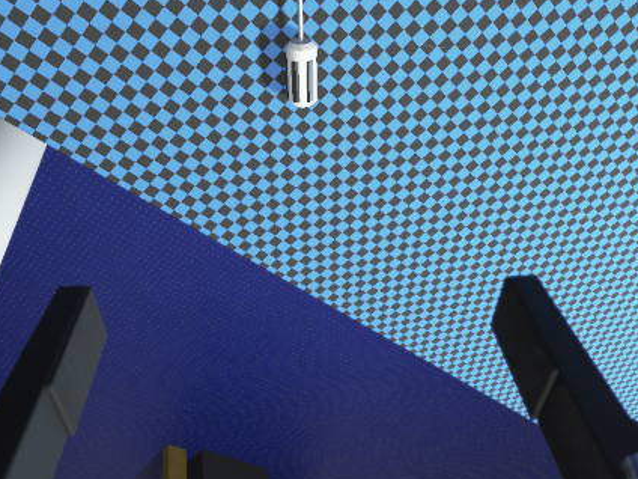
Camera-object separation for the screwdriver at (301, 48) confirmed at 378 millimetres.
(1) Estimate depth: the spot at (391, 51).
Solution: Depth: 418 millimetres.
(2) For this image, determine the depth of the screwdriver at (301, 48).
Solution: 378 millimetres, going by the figure you gave.
